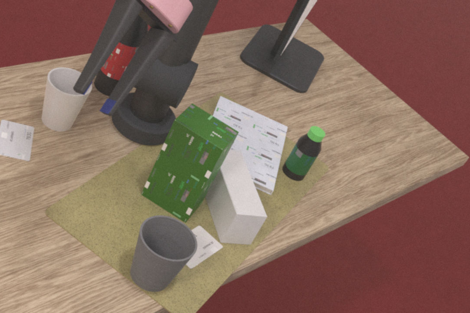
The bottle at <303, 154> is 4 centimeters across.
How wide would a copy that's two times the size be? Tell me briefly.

Going by the figure you gave, it's 8 centimeters.

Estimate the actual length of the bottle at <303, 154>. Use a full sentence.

The longest visible dimension of the bottle at <303, 154> is 10 centimeters.

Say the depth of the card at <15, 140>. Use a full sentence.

In camera coordinates, the card at <15, 140> has a depth of 112 centimeters.

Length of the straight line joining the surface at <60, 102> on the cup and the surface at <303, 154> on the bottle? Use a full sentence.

The surface at <60, 102> on the cup and the surface at <303, 154> on the bottle are 40 centimeters apart.

